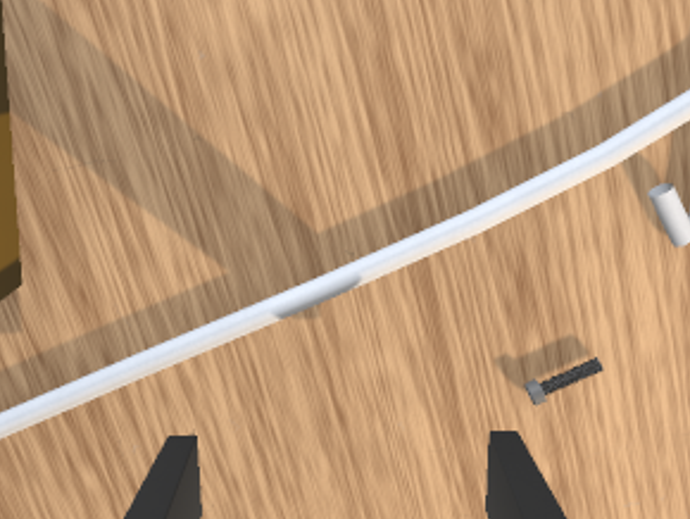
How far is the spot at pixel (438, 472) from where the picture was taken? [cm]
18.6 cm.

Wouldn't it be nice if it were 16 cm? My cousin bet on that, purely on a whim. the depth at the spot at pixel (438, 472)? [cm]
18.6 cm.

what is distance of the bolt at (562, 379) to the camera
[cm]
17.4 cm.

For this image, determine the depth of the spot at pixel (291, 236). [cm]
16.4 cm.

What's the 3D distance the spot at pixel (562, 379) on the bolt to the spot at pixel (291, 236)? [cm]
7.9 cm.

